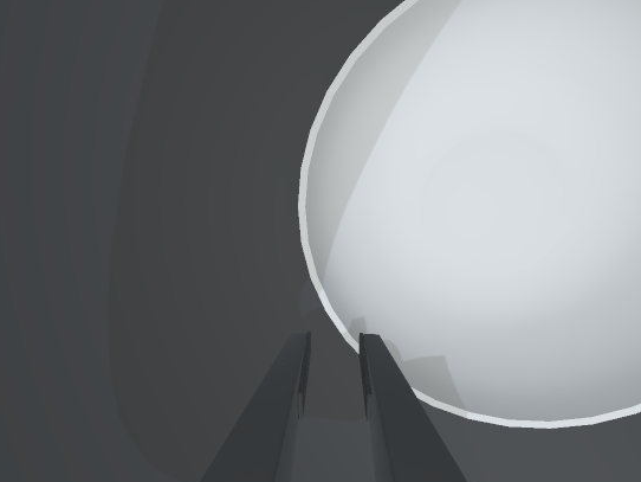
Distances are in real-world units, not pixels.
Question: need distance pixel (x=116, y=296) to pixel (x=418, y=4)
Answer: ~22 centimeters

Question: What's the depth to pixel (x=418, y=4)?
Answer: Close to 11 centimeters.

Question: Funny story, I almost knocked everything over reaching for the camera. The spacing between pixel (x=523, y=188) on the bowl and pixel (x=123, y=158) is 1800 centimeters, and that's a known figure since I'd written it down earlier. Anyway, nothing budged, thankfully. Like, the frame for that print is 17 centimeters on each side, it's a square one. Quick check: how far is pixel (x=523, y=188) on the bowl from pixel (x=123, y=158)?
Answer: About 22 centimeters, going by the photo. Is 1800 centimeters a typo?

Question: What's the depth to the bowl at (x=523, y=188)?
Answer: 15 centimeters or so.

